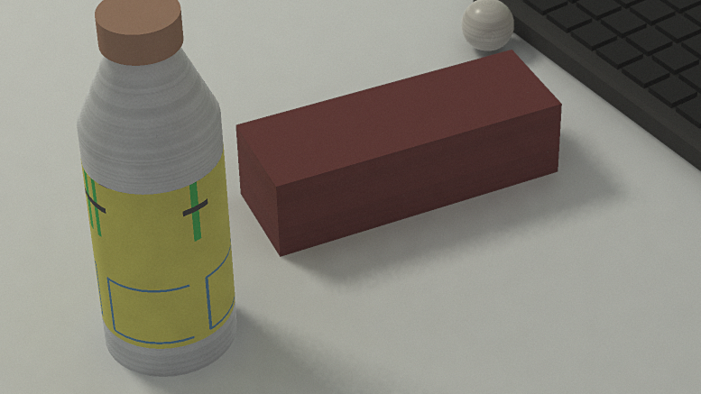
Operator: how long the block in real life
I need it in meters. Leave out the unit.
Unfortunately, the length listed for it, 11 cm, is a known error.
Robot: 0.144
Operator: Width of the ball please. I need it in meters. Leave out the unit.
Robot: 0.025
